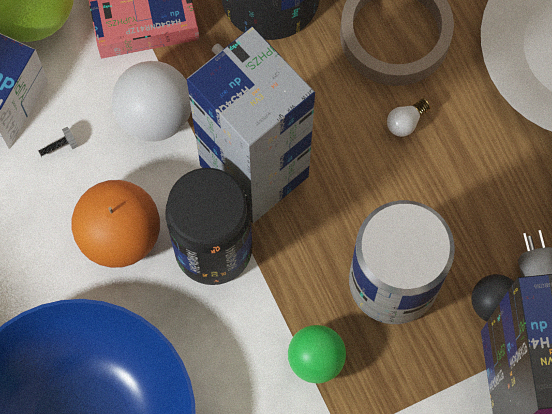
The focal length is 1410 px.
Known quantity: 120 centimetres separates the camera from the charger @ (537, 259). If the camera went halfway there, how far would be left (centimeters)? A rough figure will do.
60 centimetres

